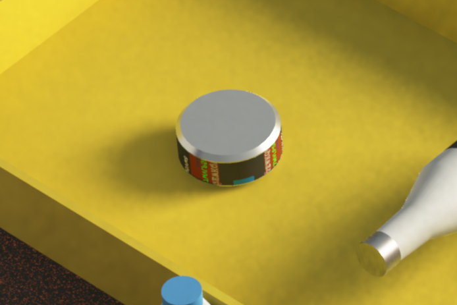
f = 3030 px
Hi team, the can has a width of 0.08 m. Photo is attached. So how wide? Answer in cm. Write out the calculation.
Actual span = 8.0 cm, as given
There's nothing to calculate: the width is 8.0 cm.
